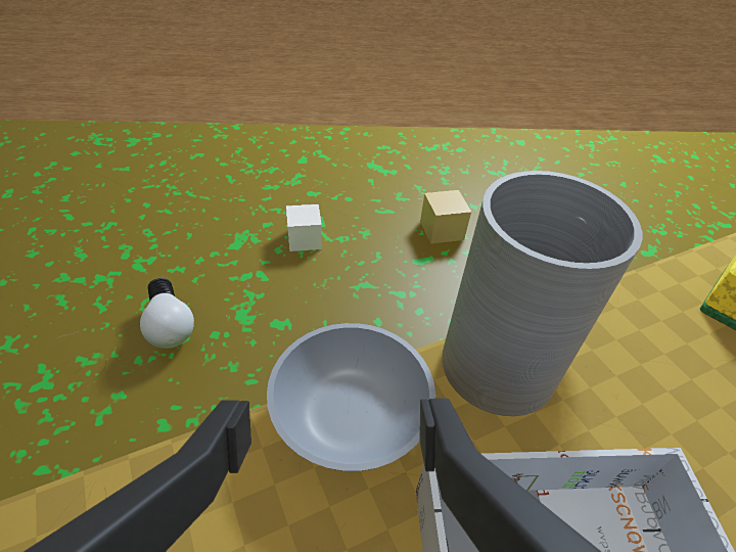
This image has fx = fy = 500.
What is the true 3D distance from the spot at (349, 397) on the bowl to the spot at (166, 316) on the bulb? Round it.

11cm

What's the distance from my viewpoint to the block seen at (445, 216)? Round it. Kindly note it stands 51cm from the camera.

51cm

